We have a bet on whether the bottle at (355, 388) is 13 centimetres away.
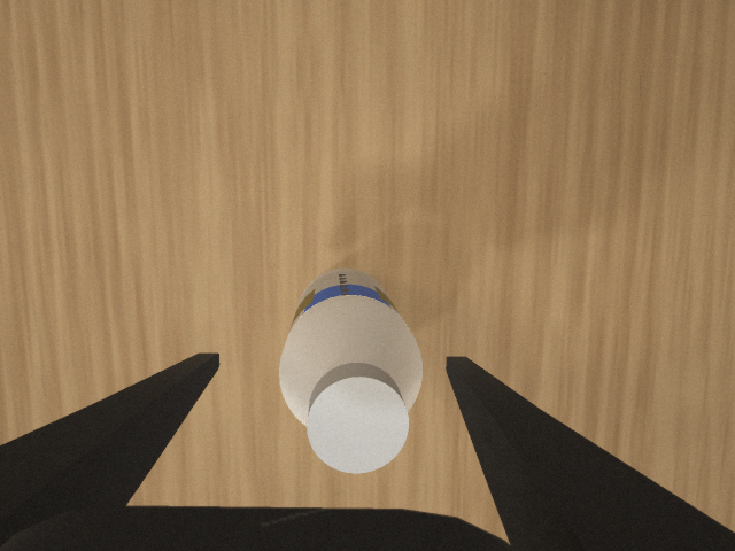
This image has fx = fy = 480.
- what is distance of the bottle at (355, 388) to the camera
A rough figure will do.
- 14 centimetres
